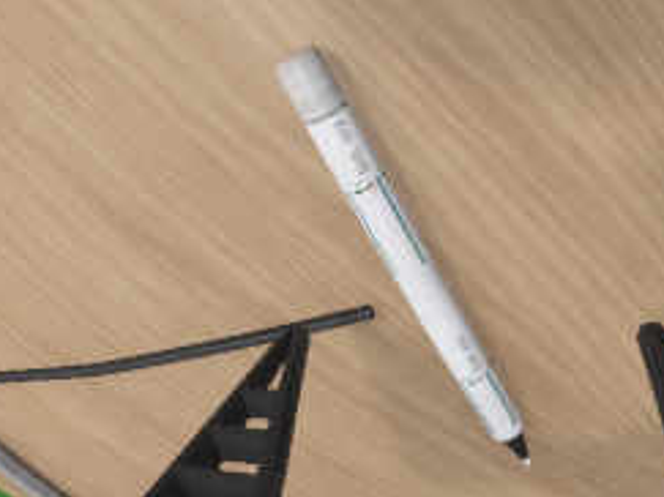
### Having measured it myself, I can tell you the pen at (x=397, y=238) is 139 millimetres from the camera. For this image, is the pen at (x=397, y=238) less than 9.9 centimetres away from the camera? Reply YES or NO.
NO

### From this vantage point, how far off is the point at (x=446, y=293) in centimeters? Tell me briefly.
14.9 centimetres from the camera.

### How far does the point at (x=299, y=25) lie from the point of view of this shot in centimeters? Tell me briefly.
12.6 centimetres from the camera.

